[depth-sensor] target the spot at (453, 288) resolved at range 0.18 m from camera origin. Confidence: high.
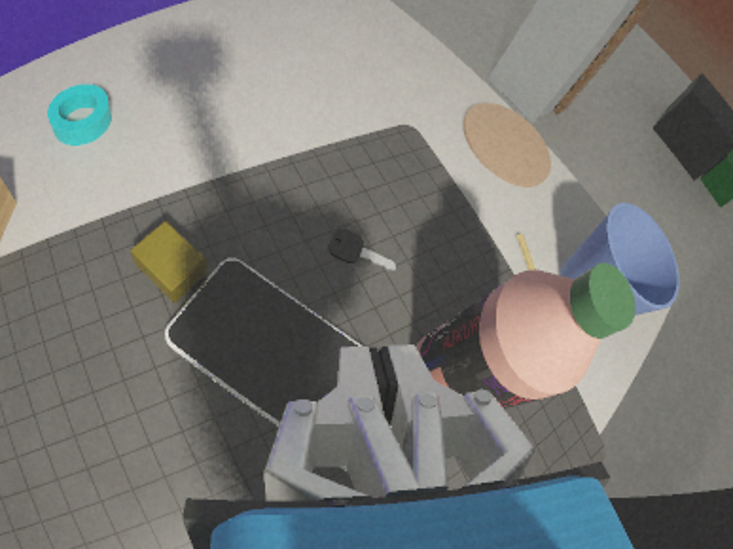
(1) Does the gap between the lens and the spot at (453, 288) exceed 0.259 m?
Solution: no
